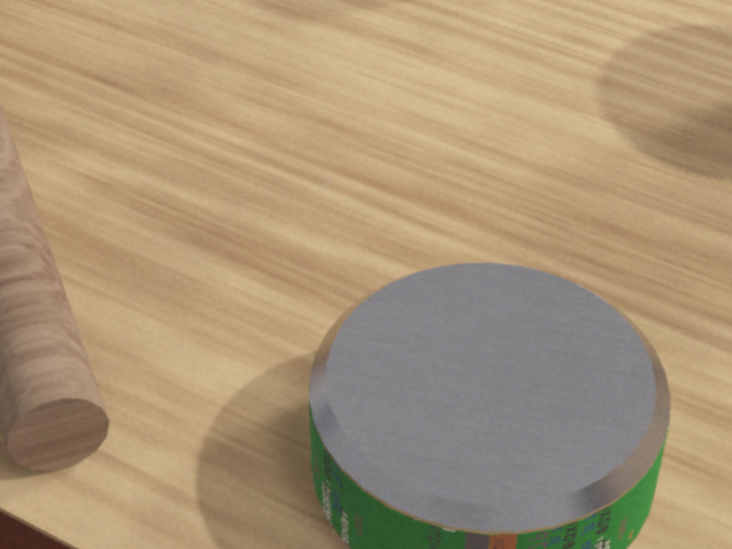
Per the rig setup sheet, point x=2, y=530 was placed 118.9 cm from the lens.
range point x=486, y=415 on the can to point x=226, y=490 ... 7.1 cm
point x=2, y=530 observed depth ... 118.9 cm
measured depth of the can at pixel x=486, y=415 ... 34.6 cm
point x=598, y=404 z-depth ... 34.9 cm
